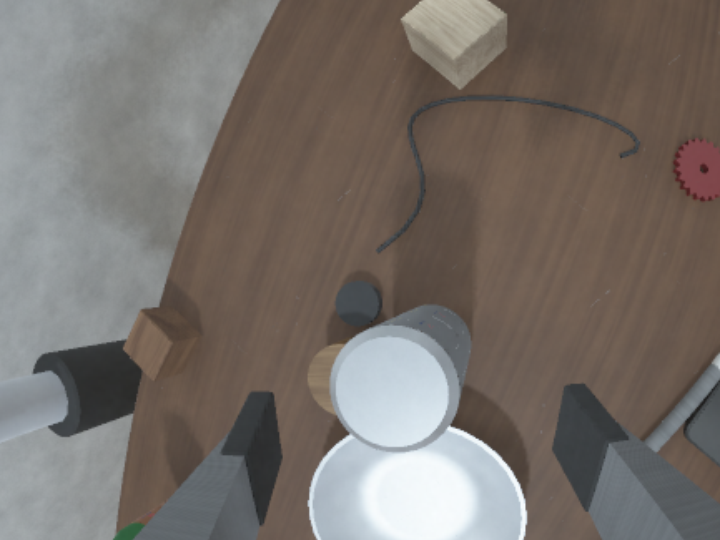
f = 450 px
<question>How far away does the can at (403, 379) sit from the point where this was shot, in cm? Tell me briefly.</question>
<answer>Close to 16.9 cm.</answer>
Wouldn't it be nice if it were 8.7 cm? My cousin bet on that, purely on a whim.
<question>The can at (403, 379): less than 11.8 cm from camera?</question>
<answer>No</answer>
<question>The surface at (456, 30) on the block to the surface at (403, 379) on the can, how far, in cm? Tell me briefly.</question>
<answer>Roughly 21.1 cm.</answer>
